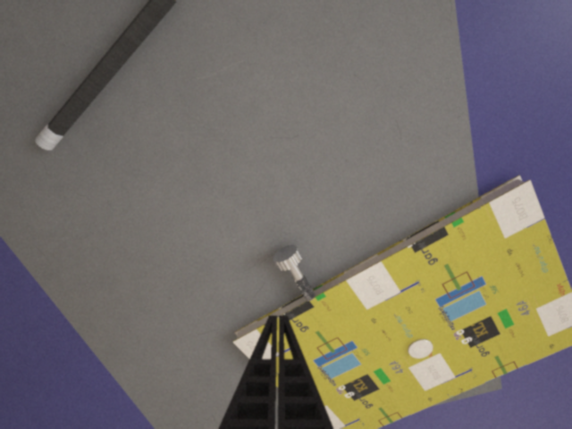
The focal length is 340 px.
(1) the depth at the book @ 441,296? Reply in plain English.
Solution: The book @ 441,296 is at a depth of 24.9 cm.
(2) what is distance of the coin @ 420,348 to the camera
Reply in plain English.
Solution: Relative to the camera, the coin @ 420,348 sits at a depth of 26.7 cm.
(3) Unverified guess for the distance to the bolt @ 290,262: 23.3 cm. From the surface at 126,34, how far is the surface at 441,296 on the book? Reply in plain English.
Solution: Measured in 3D, the distance from the surface at 441,296 on the book to the surface at 126,34 is 26.2 cm.
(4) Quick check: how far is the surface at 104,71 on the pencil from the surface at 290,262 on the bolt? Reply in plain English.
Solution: The direct distance between the surface at 104,71 on the pencil and the surface at 290,262 on the bolt works out to 15.5 cm.
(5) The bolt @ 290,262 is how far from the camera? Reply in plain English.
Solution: The bolt @ 290,262 is at a depth of 22.4 cm.
